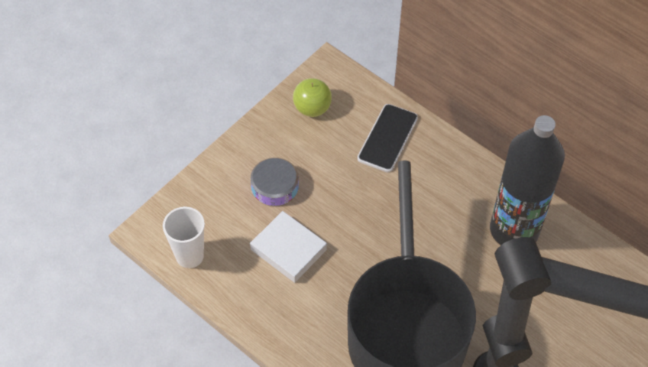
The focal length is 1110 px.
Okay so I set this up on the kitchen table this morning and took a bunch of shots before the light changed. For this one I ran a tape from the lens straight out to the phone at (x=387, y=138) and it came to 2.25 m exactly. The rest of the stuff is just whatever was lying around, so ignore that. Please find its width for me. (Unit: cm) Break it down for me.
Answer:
Distance from the camera ≈ 225.0 cm, as given
Edges: (371, 129), (403, 145)
Apparent size = √((403 - 371)² + (145 - 129)²) = 36 px
Real size = distance from the camera · apparent size / focal length = 225.0 · 36 / 1110 = 7.3 cm
